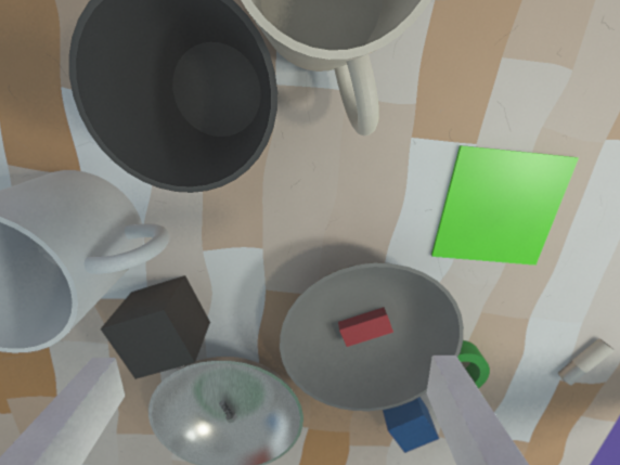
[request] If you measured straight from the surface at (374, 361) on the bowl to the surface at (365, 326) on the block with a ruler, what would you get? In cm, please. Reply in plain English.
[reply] roughly 4.5 cm
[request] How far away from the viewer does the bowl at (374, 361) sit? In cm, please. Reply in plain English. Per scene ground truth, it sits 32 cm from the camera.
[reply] That's 32 cm.
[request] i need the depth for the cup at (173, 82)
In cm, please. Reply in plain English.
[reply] The depth is 23.5 cm.
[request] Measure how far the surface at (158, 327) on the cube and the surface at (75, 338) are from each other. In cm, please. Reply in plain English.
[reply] Straight line: 12.3 cm.
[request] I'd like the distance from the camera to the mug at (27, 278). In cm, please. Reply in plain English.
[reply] The depth is 25.8 cm.
